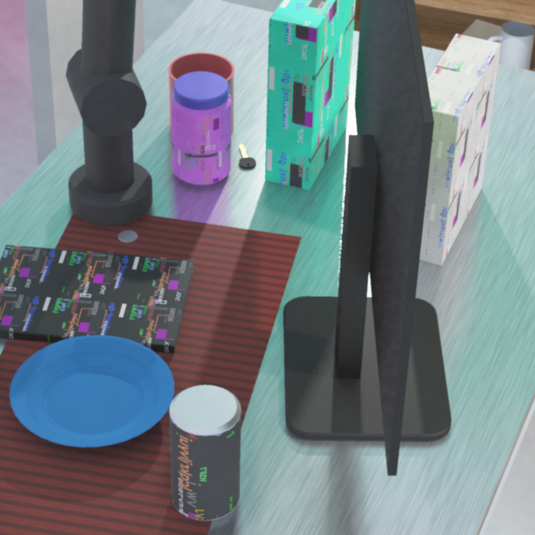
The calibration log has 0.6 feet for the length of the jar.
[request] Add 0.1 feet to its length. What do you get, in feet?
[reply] 0.7 feet
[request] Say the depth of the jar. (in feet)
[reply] roughly 8.2 feet
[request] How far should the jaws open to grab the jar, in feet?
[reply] roughly 0.3 feet
